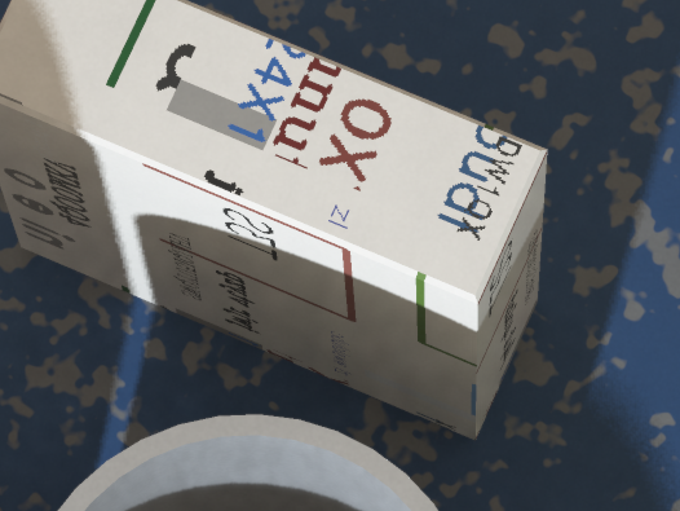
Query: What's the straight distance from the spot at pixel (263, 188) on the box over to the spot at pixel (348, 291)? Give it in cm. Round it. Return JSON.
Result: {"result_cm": 3}
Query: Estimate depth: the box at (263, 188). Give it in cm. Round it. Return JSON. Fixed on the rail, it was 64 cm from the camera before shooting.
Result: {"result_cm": 64}
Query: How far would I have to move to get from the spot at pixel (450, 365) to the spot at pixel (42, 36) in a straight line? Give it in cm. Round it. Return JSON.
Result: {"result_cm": 8}
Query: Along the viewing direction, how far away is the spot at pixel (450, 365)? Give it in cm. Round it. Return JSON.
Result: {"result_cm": 68}
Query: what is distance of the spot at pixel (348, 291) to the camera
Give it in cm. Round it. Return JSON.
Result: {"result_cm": 66}
